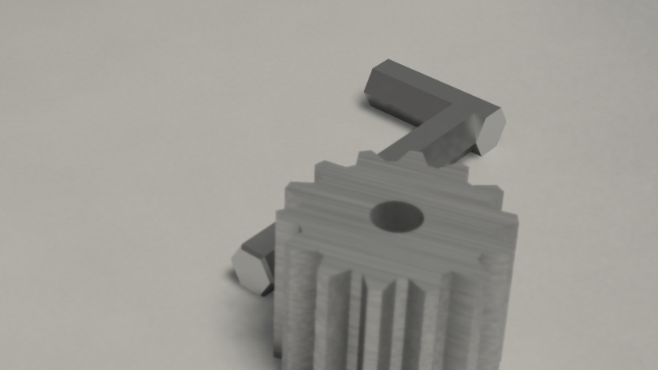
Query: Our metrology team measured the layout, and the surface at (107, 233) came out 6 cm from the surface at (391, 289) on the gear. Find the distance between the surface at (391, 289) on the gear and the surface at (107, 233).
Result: 6 cm.
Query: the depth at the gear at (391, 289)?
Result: 18.7 cm.
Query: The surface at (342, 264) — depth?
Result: 18.9 cm.
